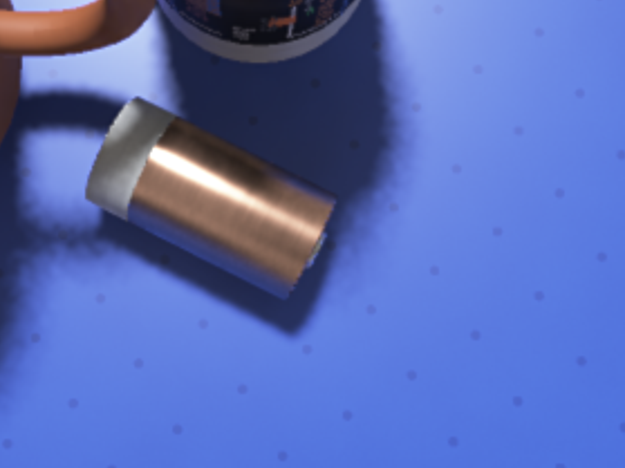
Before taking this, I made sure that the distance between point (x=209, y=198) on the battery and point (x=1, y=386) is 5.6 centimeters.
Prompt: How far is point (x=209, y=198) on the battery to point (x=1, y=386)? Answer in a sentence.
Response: A straight line from point (x=209, y=198) on the battery to point (x=1, y=386) would be 5.6 centimeters long.

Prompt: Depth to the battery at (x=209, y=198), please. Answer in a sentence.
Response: The distance from the camera to the battery at (x=209, y=198) is 17.2 centimeters.

